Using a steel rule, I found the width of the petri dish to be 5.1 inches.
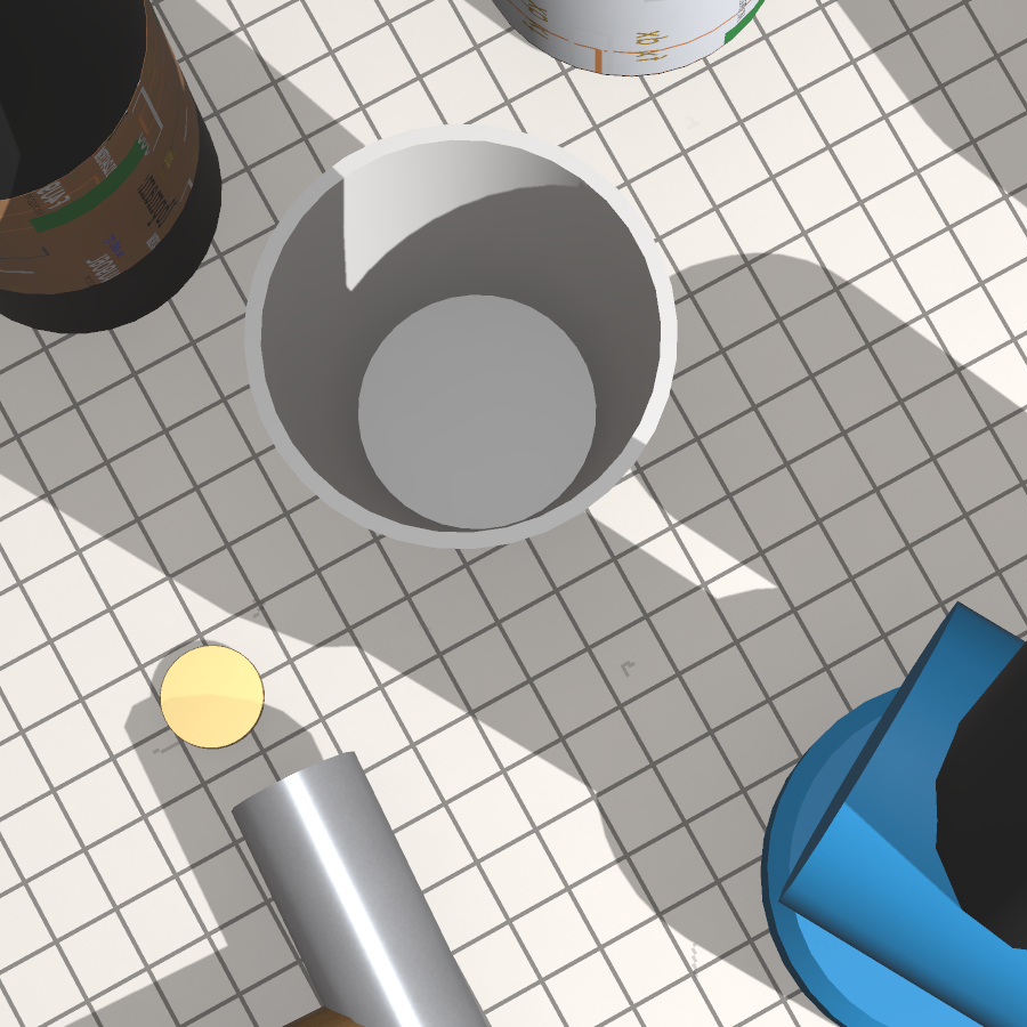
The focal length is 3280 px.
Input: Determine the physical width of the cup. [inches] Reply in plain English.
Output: Roughly 3.1 inches.
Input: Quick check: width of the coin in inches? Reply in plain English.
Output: I'd estimate 0.8 inches.
